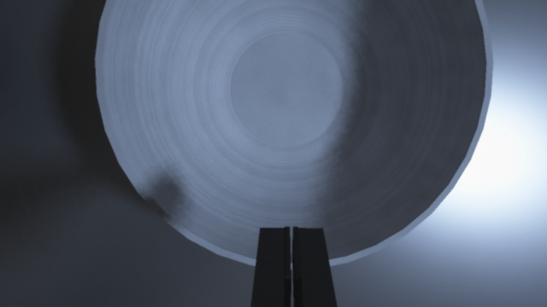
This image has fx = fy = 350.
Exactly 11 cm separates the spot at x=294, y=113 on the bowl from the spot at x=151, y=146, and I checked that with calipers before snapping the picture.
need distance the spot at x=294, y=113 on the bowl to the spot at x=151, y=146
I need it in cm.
11 cm
